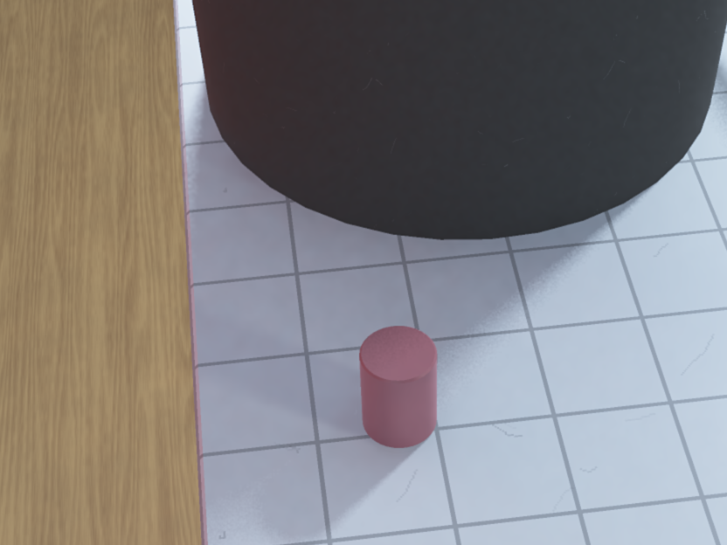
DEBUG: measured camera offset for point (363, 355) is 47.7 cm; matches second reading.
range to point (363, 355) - 47.7 cm
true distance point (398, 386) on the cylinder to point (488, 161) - 10.2 cm
